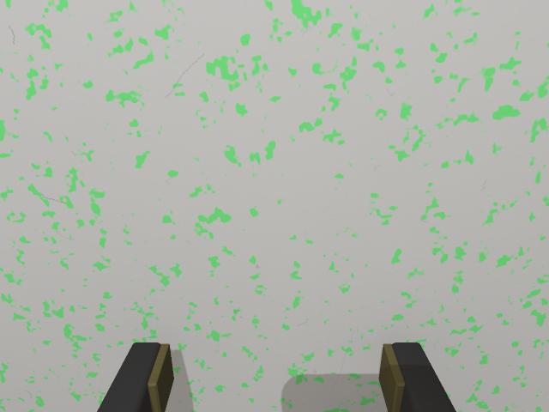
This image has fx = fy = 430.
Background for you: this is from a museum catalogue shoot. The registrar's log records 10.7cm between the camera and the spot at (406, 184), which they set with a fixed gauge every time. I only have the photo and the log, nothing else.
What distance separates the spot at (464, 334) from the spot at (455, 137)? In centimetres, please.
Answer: Straight line: 5.9cm.
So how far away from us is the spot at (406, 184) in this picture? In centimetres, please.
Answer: You said it's 10.7cm.
